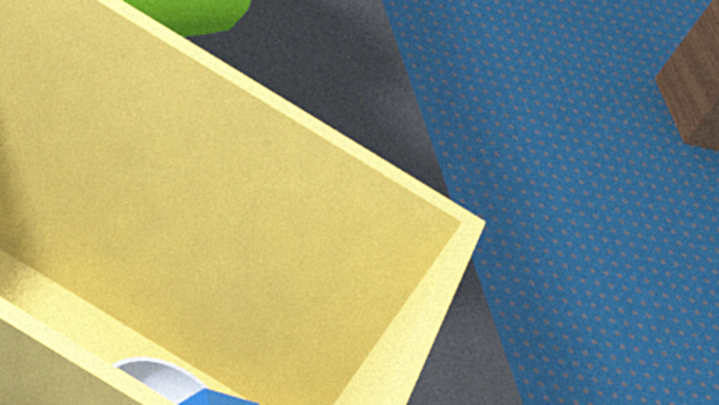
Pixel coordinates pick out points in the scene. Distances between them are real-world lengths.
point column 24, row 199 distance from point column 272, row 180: 0.2 metres.
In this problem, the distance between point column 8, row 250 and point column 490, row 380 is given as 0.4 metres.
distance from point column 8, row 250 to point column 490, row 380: 0.4 metres.
